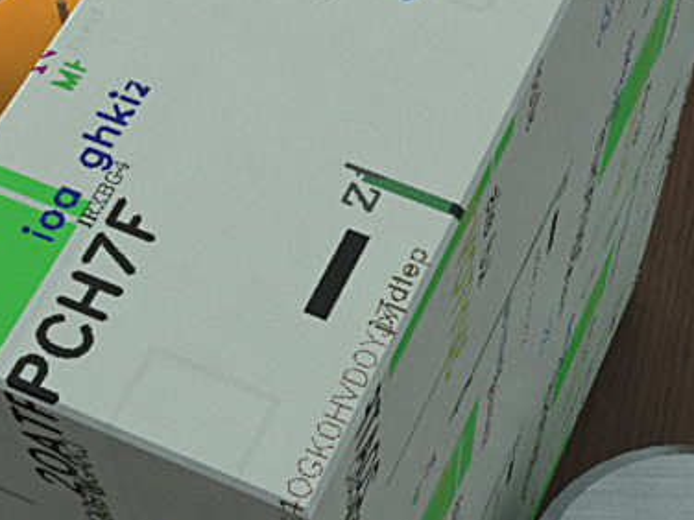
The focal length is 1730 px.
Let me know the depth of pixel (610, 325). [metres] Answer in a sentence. In camera coordinates, pixel (610, 325) has a depth of 0.47 metres.
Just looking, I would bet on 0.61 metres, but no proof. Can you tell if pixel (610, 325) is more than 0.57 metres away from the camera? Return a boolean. false
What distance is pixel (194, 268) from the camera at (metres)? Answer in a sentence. The depth of pixel (194, 268) is 0.19 metres.
